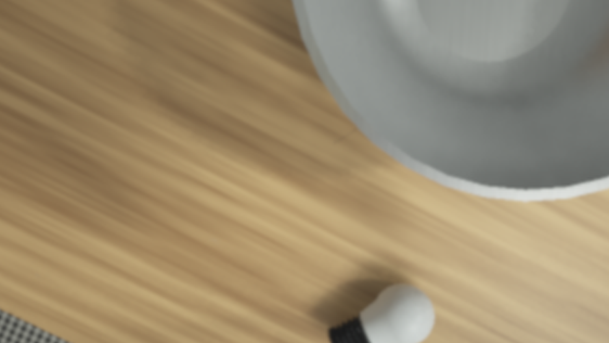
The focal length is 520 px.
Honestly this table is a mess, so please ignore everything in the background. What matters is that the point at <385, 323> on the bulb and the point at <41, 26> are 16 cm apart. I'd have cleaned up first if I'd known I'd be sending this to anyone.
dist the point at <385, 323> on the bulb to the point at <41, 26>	16 cm.
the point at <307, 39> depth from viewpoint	14 cm.
